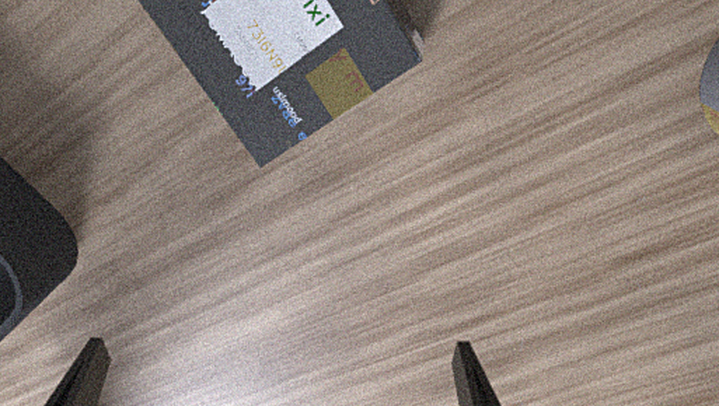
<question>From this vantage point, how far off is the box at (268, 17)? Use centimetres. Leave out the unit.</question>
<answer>22.9</answer>
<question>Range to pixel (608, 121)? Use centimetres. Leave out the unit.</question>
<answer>29.1</answer>
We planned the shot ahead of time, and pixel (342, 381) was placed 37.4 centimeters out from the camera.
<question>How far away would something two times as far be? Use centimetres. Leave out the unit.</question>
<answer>74.8</answer>
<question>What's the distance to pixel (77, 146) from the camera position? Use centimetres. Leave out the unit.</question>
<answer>33.2</answer>
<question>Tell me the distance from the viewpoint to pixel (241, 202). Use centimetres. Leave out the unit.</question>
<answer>33.2</answer>
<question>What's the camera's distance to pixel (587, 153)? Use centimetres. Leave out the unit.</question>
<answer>29.8</answer>
